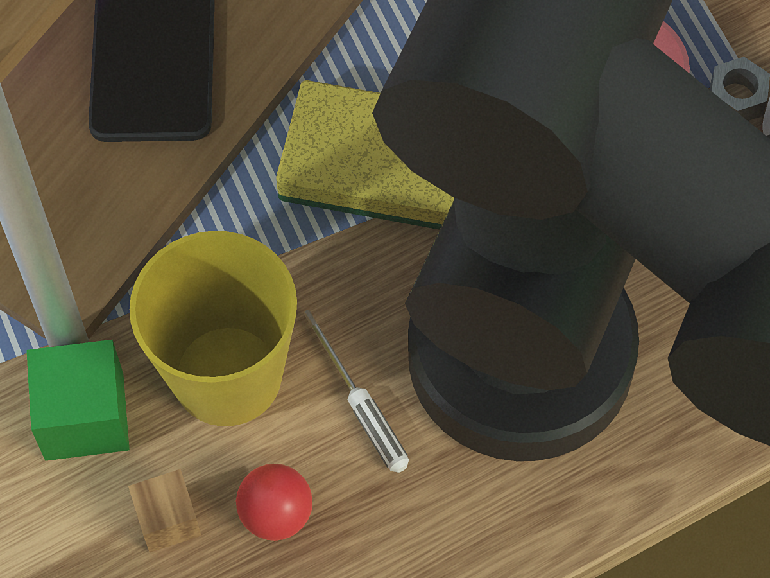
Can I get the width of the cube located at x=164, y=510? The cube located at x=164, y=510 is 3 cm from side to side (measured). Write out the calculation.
Real span ≈ 3.0 cm (as stated)
No estimate is needed, so the answer is 3.0 cm.
